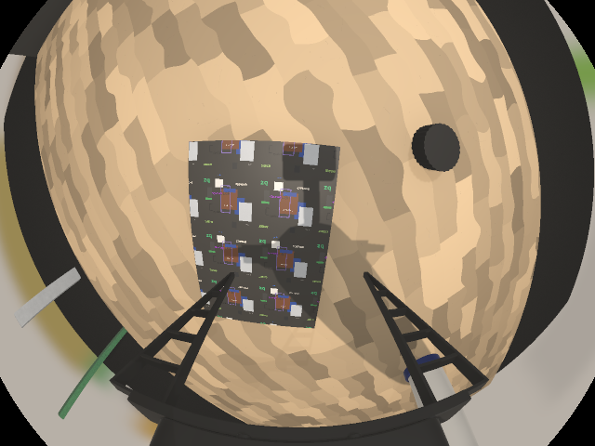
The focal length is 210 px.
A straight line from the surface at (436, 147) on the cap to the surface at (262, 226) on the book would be 20 cm long.
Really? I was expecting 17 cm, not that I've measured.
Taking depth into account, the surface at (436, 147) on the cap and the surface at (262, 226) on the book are 20 cm apart.
